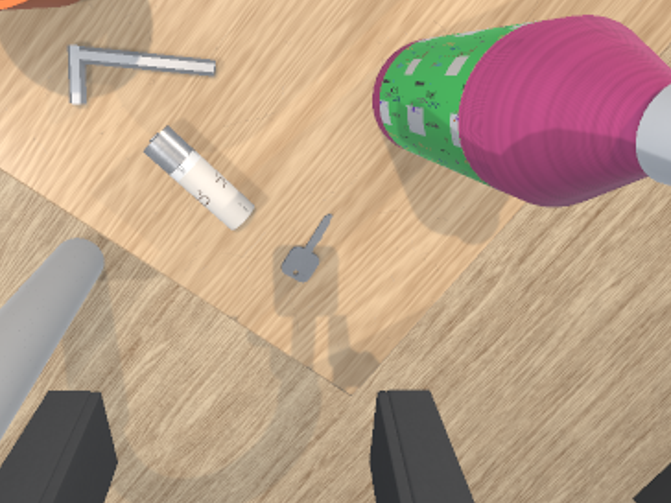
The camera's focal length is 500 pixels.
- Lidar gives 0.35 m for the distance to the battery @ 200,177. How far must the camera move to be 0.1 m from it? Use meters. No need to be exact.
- 0.25 m
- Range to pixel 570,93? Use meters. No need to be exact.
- ~0.2 m
